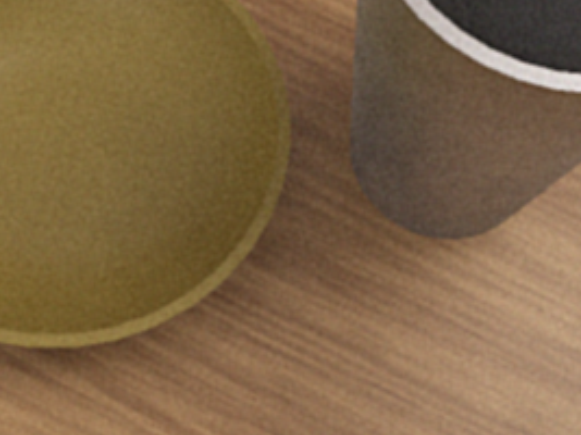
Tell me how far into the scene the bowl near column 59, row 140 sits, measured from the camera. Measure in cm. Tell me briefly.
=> Somewhere near 27.8 cm.
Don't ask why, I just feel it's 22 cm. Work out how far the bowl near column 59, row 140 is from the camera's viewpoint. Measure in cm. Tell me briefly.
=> 27.8 cm from the camera.
